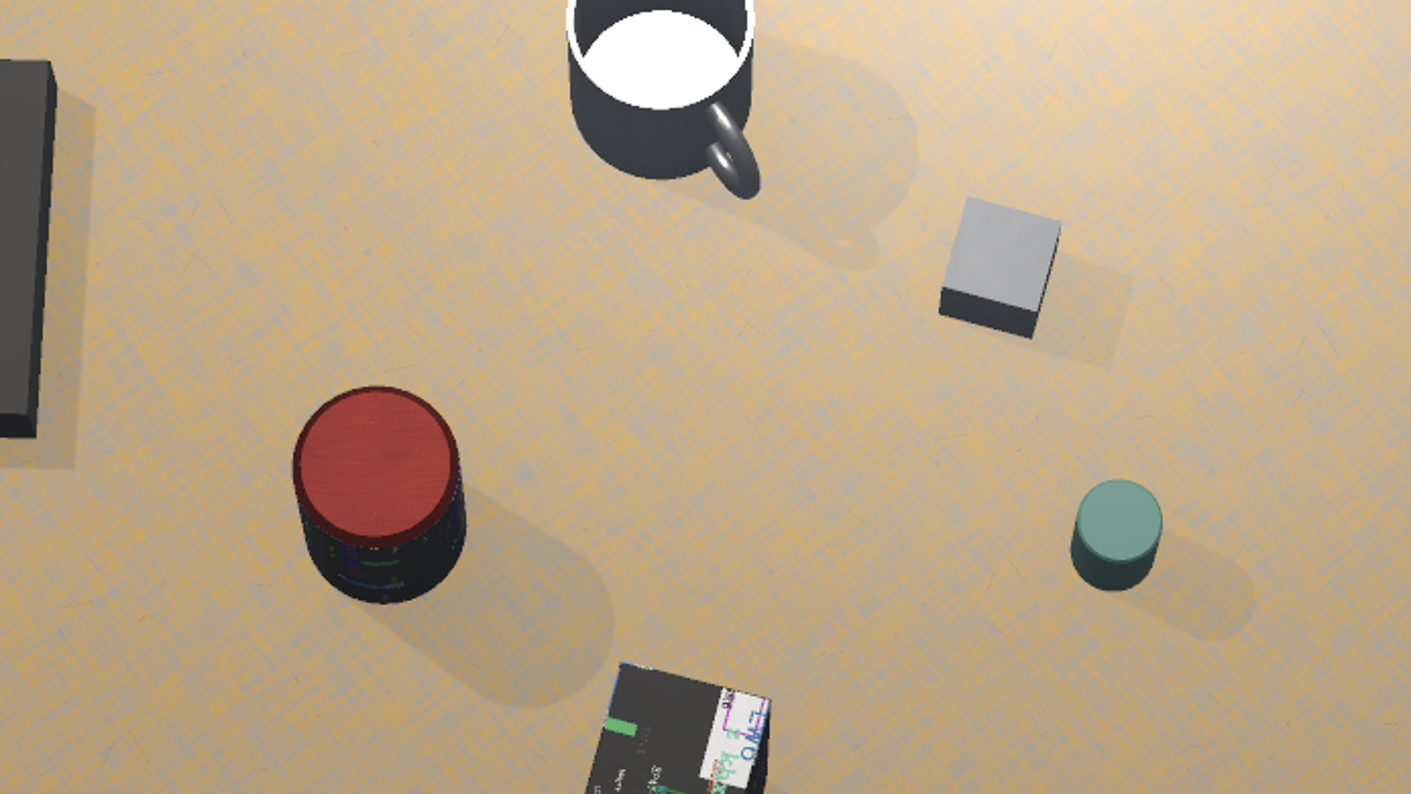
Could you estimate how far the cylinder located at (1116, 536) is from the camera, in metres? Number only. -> 3.02
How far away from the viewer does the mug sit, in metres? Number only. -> 3.15
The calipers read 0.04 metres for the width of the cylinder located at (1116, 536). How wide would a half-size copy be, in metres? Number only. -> 0.02
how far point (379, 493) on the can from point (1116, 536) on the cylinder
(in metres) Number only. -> 0.36
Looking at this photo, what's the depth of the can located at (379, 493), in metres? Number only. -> 3.19
